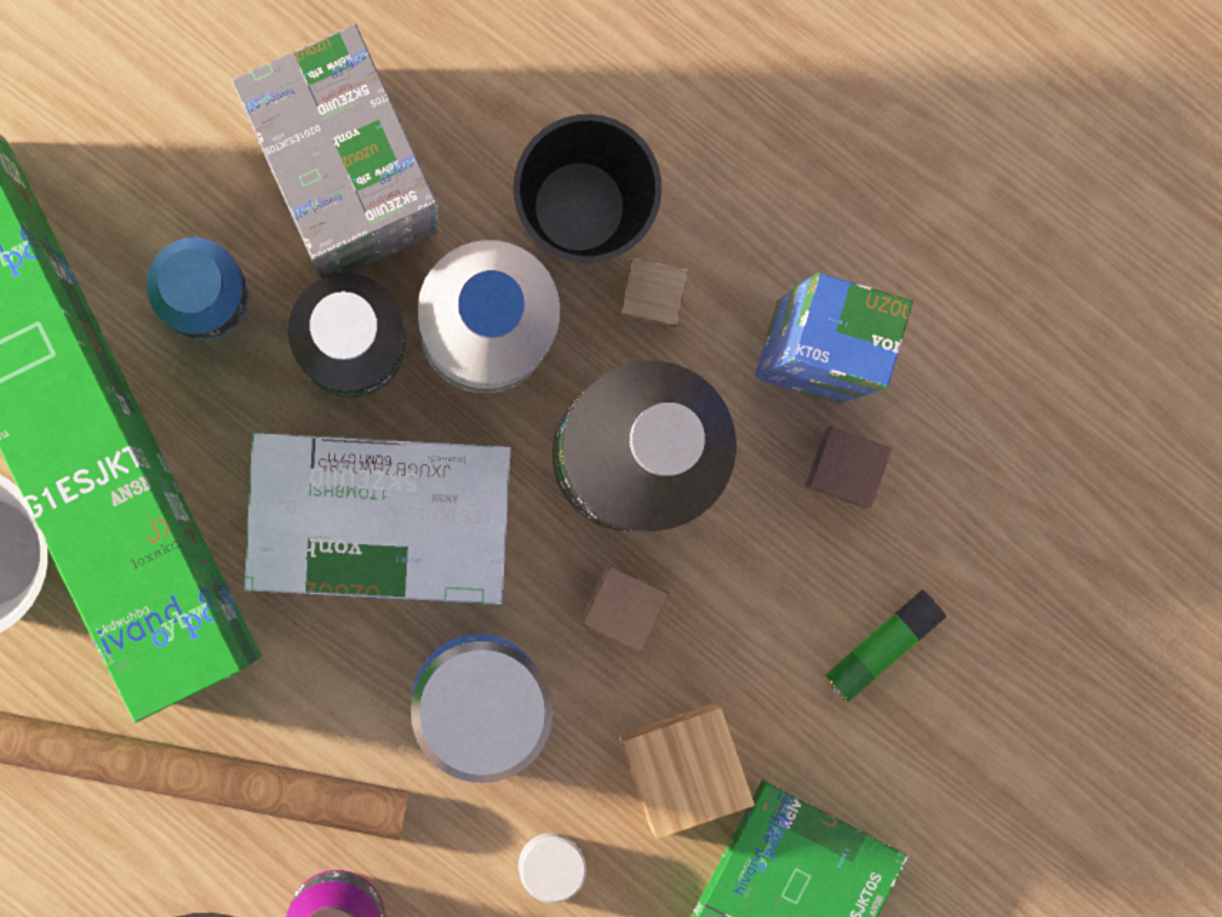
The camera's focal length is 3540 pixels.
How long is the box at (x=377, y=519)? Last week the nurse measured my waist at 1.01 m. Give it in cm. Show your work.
Depth ≈ 169.0 cm
Edges: (249, 511), (506, 525)
Apparent size = √((506 − 249)² + (525 − 511)²) = 257 px
True size = depth × apparent size / focal length = 169.0 × 257 / 3540 = 12.3 cm
